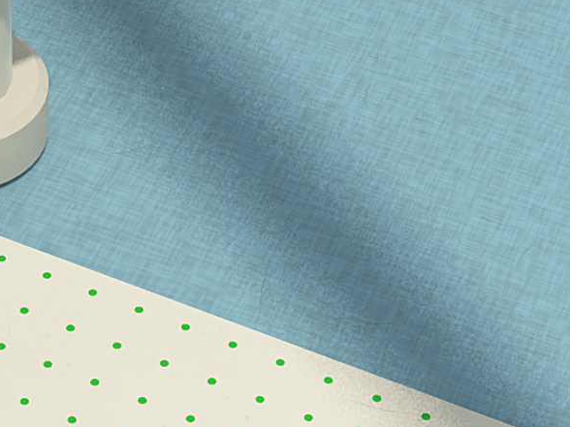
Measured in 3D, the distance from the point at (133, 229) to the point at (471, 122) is 6.3 inches.
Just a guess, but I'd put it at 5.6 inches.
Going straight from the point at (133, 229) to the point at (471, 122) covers 6.3 inches.
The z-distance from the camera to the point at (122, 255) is 42.9 inches.
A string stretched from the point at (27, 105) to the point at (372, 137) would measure 6 inches.
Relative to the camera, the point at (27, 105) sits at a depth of 43.1 inches.
